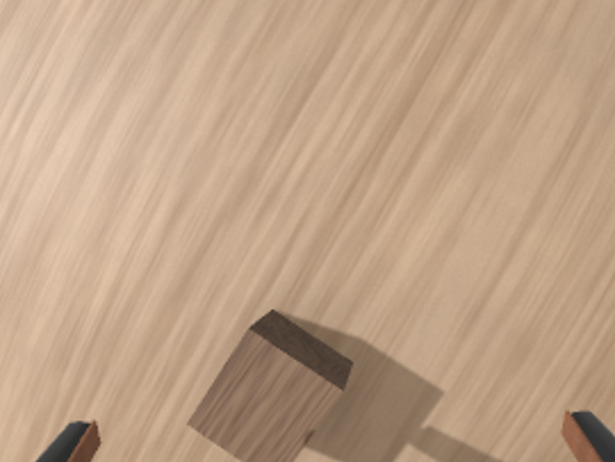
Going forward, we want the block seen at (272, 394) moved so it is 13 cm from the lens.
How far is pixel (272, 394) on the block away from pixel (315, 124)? 8.9 cm
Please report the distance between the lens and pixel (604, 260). 19.1 cm
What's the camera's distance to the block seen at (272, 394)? 17.4 cm
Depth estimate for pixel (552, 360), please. 19.5 cm
